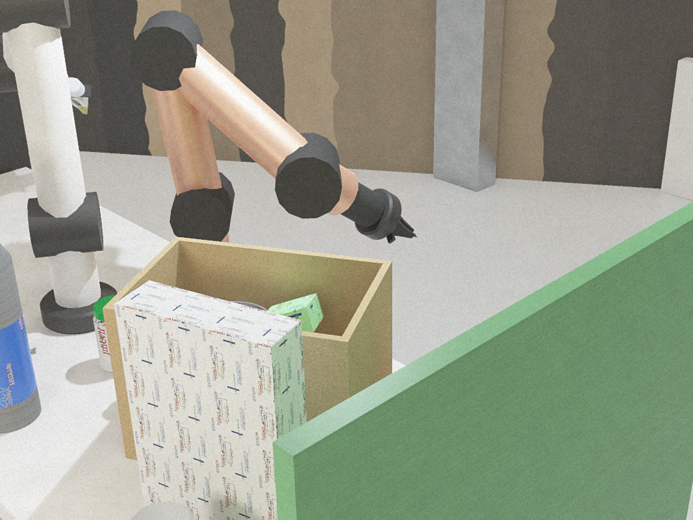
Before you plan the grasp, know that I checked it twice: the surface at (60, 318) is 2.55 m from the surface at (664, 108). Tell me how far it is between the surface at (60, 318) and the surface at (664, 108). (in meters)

2.55 m

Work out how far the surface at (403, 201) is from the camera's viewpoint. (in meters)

3.5 m

